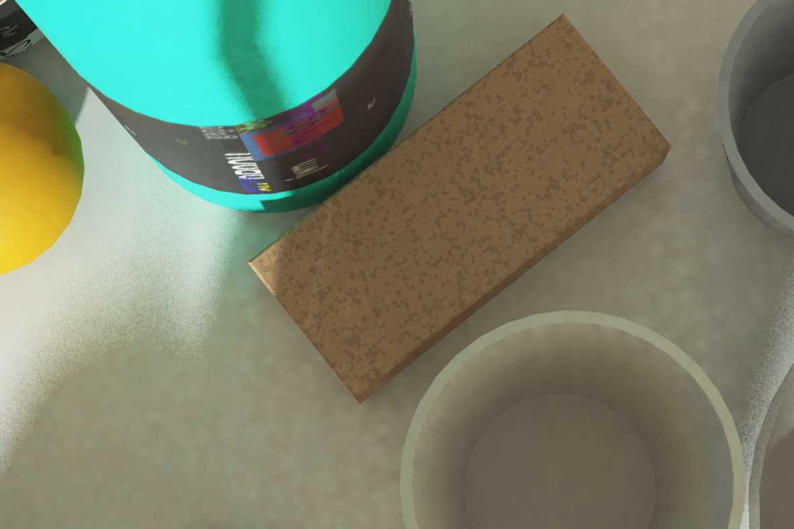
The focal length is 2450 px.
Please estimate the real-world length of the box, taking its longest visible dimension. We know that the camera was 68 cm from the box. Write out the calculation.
Distance from the camera = 68.0 cm (your figure)
Edges: (303, 333), (619, 82)
Size in pixels = sqrt((619 - 303)^2 + (333 - 82)^2) = 404 px
Physical size = distance from the camera * size in pixels / focal length = 68.0 * 404 / 2450 = 11.2 cm
